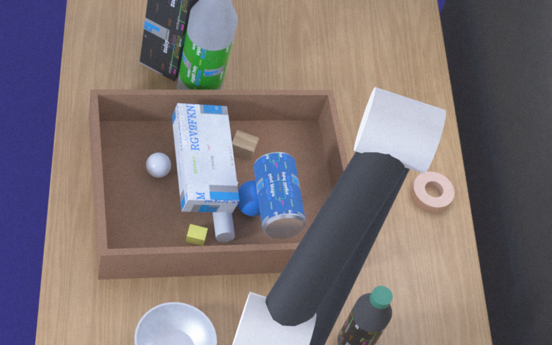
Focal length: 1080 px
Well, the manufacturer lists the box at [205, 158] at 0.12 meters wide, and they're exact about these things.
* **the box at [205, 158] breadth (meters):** 0.12
